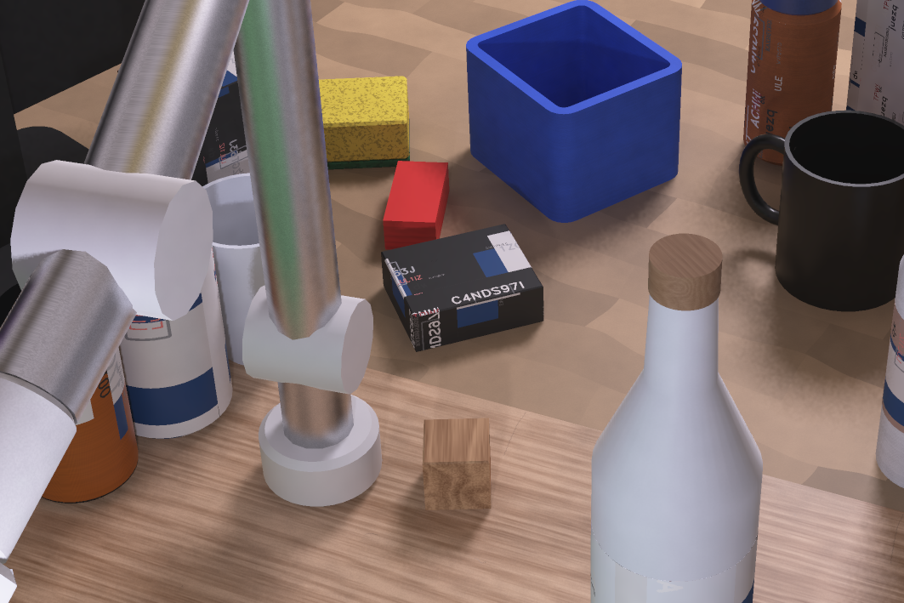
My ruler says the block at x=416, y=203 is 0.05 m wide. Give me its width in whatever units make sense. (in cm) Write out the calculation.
True span = 5.0 cm (as stated)
No estimate is needed, so the answer is 5.0 cm.
